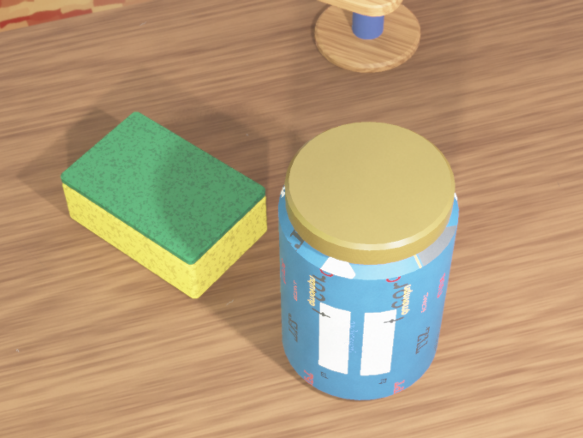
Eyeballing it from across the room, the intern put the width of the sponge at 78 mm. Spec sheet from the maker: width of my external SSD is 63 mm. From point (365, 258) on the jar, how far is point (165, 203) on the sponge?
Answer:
178 mm
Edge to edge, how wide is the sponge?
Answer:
77 mm
